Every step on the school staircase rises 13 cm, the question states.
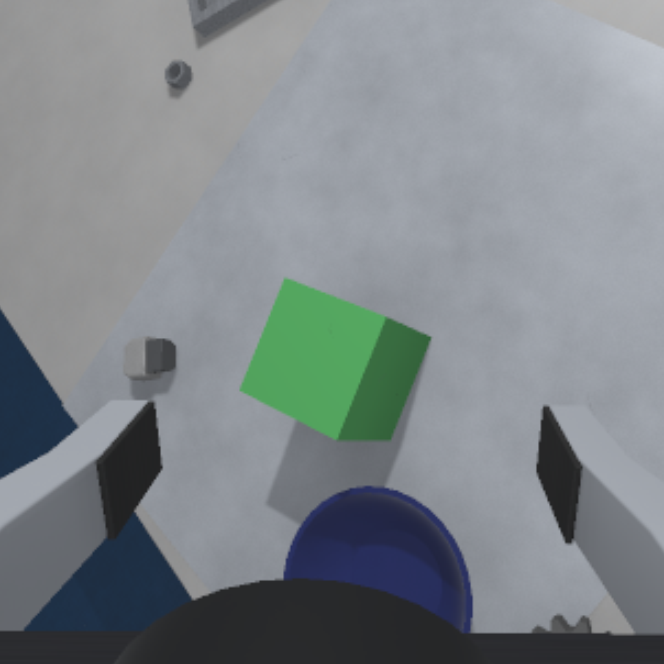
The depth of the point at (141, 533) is 145 cm.
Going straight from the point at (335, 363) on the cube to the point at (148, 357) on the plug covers 16 cm.
